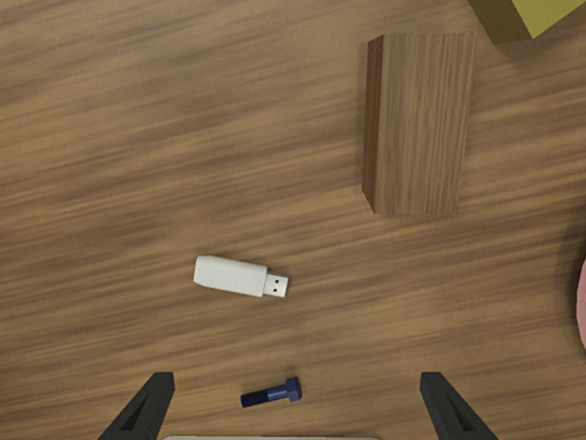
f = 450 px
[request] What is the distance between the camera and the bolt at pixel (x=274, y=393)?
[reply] 26 cm
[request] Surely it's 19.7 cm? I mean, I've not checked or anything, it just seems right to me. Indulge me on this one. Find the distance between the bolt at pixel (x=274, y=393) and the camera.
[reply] 26 cm
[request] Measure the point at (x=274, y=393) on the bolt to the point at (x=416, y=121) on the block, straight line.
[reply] 17.3 cm
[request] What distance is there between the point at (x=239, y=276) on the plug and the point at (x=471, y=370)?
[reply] 14.8 cm
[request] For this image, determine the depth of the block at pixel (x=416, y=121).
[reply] 18 cm
